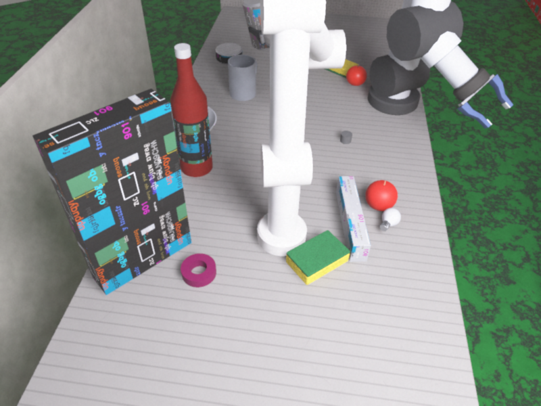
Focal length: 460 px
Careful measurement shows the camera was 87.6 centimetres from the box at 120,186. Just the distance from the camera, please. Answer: That's 87.6 centimetres.
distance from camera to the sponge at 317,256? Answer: 106.2 centimetres from the camera.
